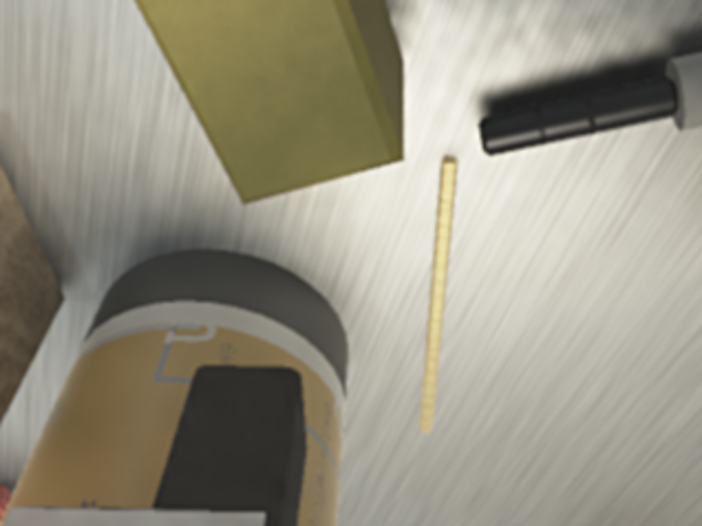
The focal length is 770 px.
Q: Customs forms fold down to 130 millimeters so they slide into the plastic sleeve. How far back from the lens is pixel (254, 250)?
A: 144 millimeters.
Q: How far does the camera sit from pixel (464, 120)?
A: 125 millimeters.
